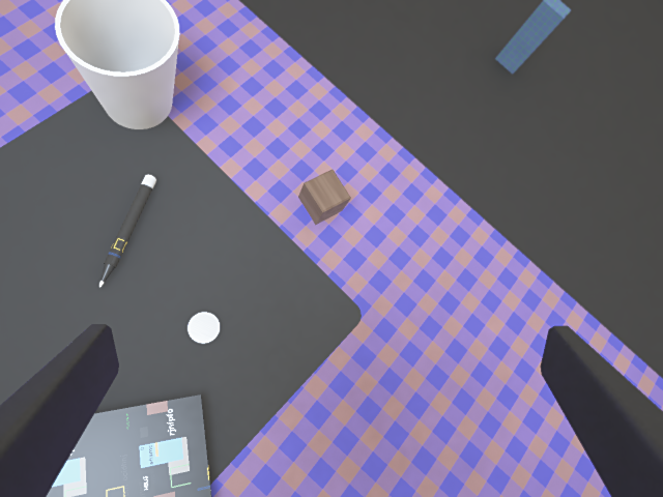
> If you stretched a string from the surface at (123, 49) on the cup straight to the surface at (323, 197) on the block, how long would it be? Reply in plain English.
Measured point to point, the surface at (123, 49) on the cup and the surface at (323, 197) on the block are 200mm apart.
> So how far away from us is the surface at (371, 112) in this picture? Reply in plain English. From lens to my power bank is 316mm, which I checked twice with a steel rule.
The depth of the surface at (371, 112) is 1567mm.
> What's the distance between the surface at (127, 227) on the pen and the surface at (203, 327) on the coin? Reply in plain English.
Going straight from the surface at (127, 227) on the pen to the surface at (203, 327) on the coin covers 96mm.
